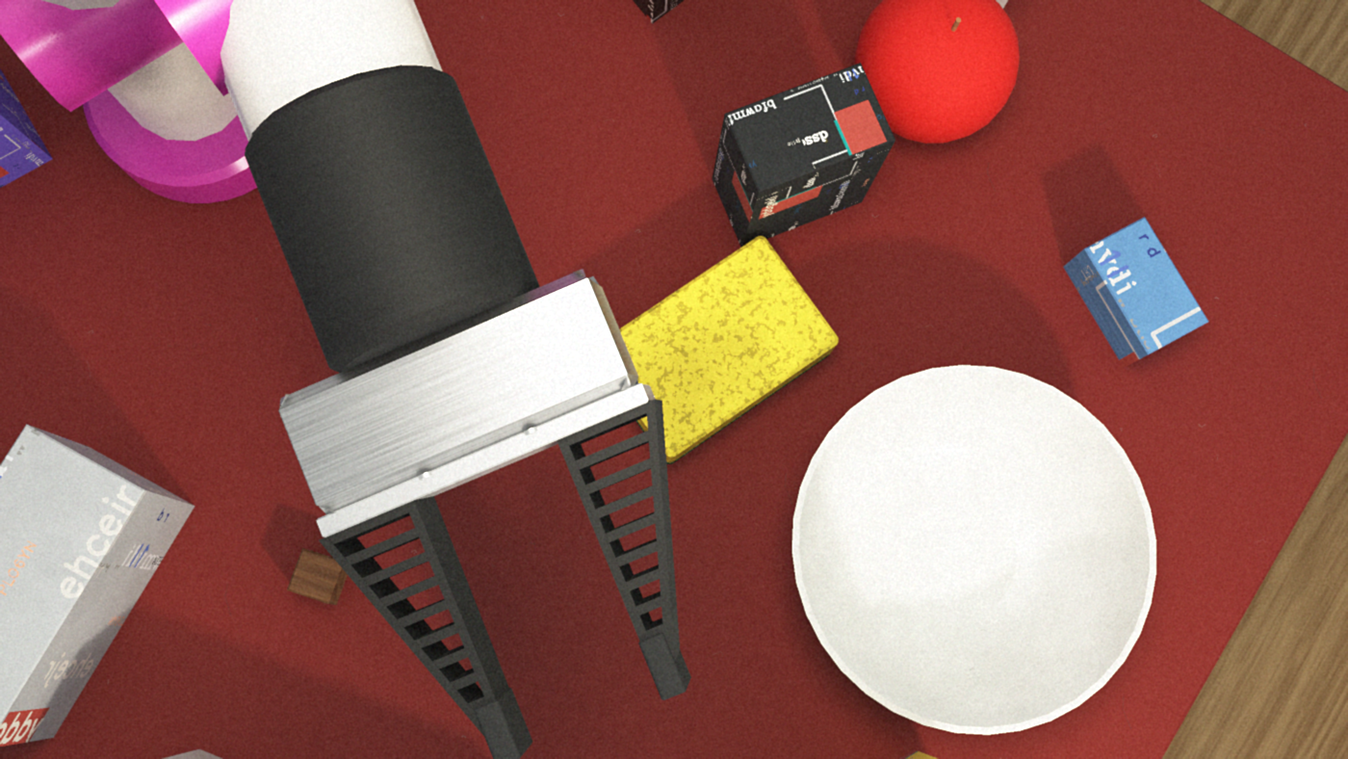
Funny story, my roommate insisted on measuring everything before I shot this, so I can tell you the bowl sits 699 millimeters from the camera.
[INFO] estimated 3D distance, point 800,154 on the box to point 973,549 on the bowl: 218 millimeters
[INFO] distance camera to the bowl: 699 millimeters
